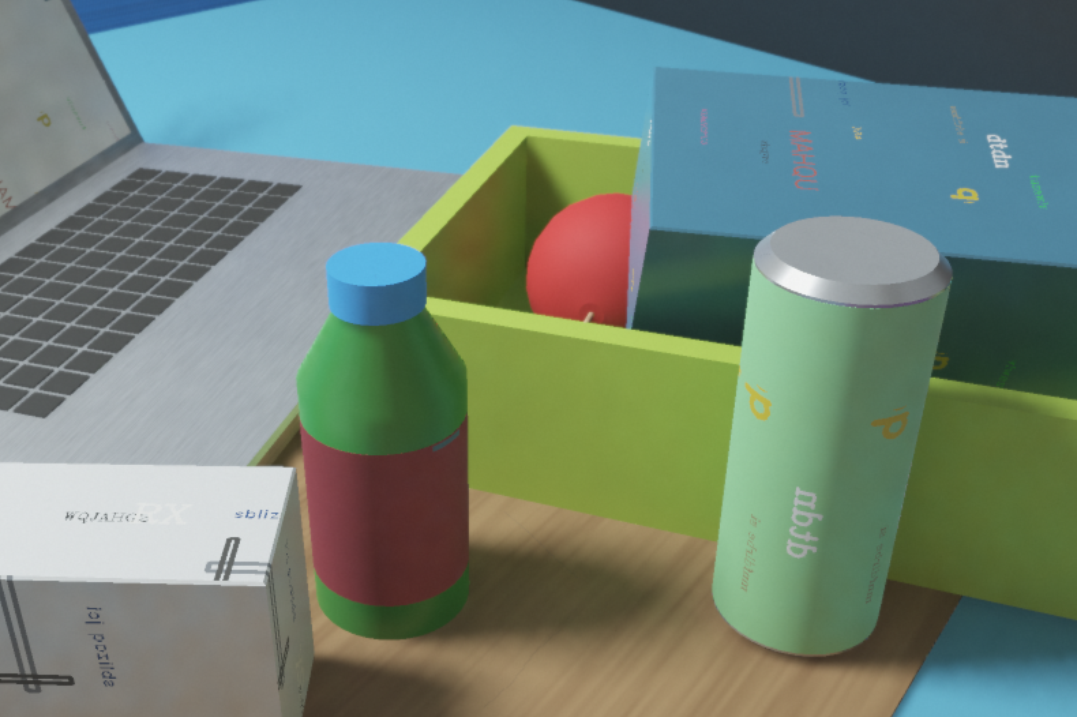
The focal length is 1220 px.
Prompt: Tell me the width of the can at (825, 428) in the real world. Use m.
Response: Approximately 0.051 m.

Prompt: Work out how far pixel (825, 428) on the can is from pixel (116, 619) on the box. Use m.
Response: I'd say 0.204 m.

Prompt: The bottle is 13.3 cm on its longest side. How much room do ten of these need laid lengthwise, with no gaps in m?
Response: That comes to 1.33 m.

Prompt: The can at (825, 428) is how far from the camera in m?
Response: Depth: 0.346 m.

